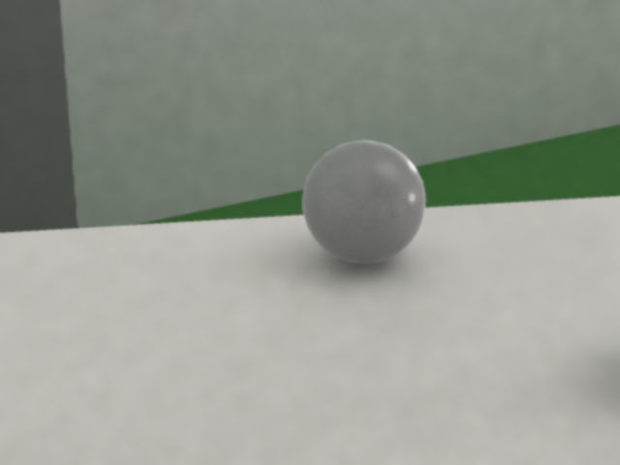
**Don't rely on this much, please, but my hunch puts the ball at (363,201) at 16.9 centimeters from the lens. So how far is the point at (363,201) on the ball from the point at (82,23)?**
Just about 355.2 centimeters.

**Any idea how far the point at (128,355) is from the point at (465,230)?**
Just about 14.8 centimeters.

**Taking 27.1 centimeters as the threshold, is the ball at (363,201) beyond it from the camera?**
yes

